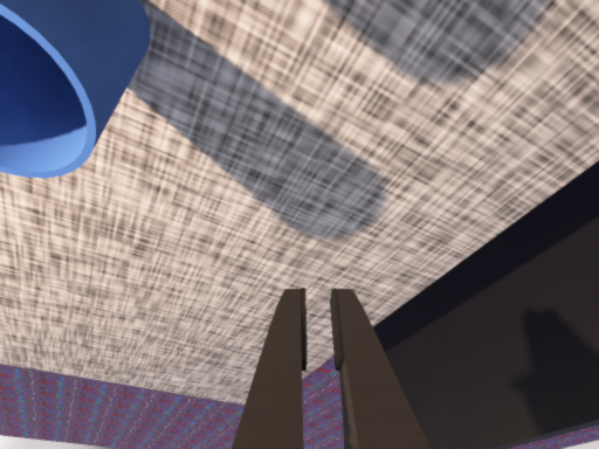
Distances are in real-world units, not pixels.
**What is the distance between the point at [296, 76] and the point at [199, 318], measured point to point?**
Around 11.9 in

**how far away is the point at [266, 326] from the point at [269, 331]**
Around 12.2 in

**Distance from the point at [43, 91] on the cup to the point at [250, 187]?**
Around 5.3 in

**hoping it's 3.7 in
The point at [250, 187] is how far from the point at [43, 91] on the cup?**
Around 5.3 in

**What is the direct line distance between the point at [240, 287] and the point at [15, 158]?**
Around 9.5 in

